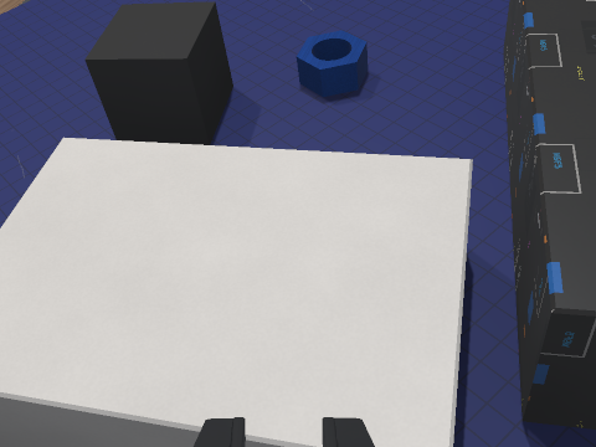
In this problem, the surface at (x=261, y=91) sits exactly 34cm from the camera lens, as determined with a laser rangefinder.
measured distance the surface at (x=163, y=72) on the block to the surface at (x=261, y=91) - 7cm
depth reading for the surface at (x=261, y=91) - 34cm
